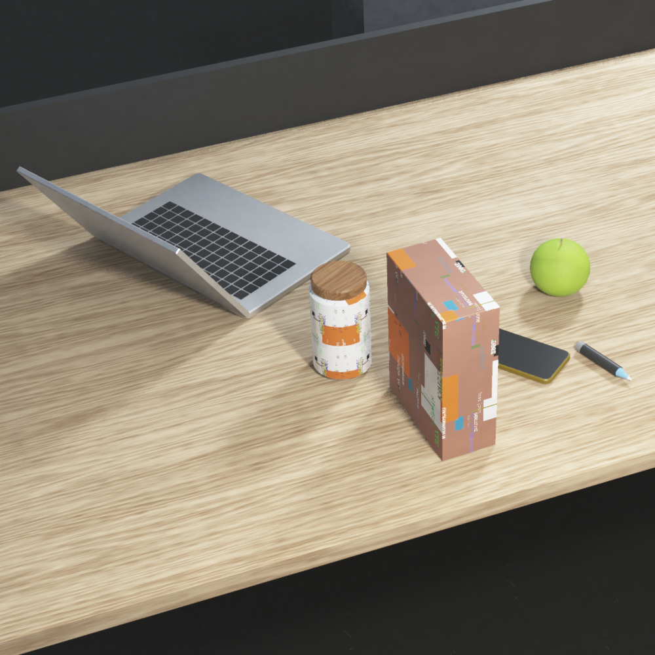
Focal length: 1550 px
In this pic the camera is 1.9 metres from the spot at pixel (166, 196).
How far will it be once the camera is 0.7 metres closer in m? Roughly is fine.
1.2 metres
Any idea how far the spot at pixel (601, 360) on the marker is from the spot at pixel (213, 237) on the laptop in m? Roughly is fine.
0.5 metres
